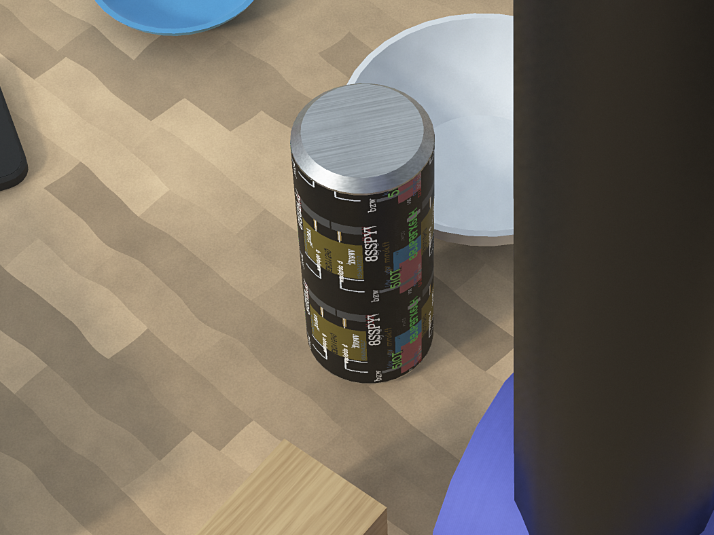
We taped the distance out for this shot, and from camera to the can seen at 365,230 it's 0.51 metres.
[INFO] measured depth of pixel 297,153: 0.5 metres.
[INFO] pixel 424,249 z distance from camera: 0.53 metres.
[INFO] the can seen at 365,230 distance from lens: 0.51 metres.
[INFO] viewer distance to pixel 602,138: 0.26 metres.
